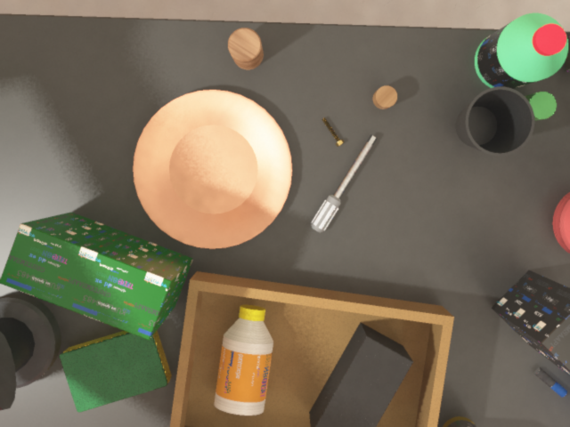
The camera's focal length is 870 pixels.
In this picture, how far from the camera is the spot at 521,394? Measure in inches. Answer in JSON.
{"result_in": 41.7}
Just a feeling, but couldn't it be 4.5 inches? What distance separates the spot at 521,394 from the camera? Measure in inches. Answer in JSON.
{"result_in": 41.7}
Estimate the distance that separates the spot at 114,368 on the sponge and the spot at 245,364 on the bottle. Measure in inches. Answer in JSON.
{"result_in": 6.2}
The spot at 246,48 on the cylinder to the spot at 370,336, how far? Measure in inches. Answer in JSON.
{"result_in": 13.7}
